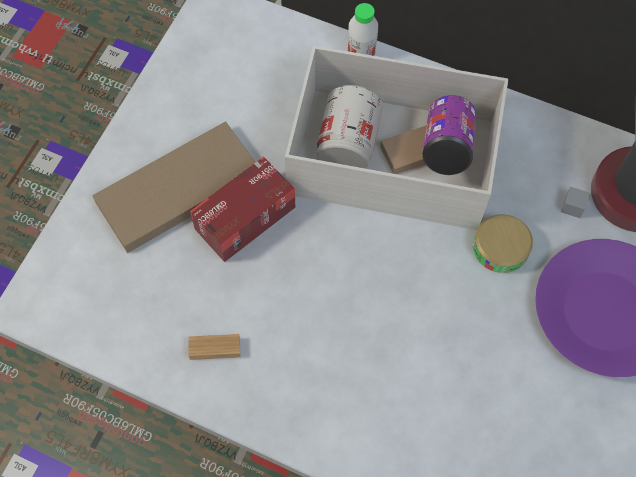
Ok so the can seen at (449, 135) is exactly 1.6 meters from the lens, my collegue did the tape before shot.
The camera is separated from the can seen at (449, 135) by 1.6 meters.
